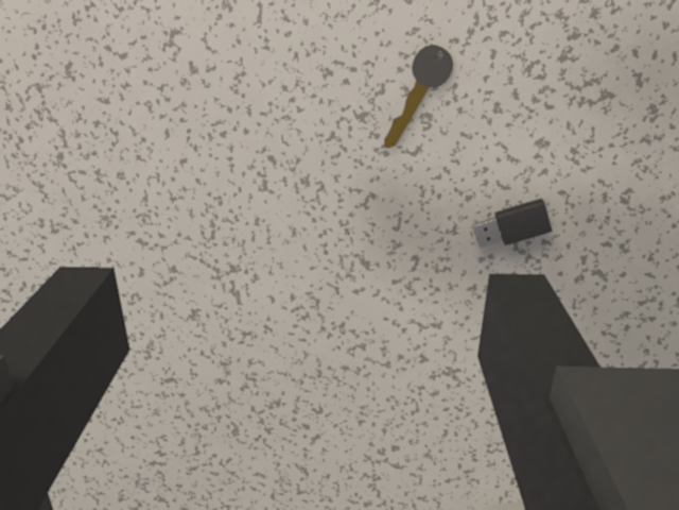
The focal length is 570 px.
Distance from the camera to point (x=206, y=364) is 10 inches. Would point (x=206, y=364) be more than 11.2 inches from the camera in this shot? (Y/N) N.
